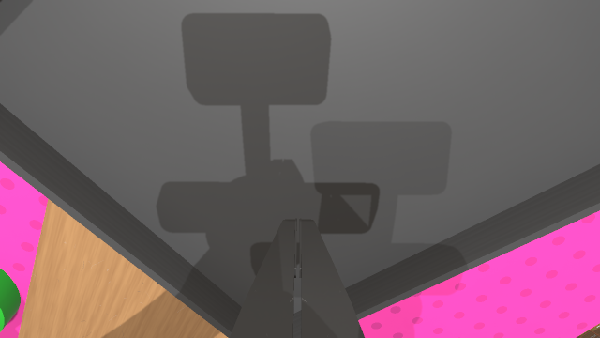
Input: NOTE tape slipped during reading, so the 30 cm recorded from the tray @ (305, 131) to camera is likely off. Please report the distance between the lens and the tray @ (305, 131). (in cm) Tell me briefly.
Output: The depth is 22.3 cm.
